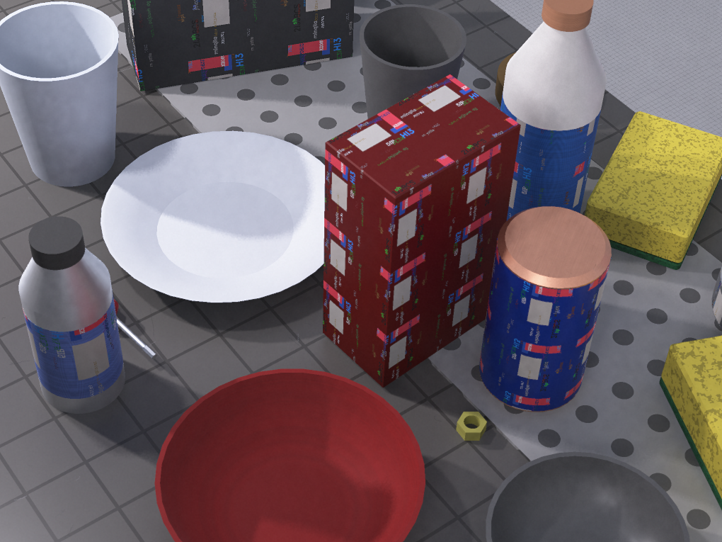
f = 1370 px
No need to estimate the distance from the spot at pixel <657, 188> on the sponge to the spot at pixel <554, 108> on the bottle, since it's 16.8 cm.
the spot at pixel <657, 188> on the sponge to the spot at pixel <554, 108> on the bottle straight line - 16.8 cm.
